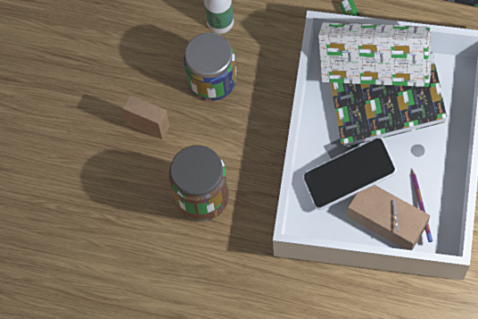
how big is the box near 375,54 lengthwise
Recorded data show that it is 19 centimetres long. 19 centimetres
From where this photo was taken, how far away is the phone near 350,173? ~218 centimetres
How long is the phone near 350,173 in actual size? ~16 centimetres
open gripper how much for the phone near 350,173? ~7 centimetres
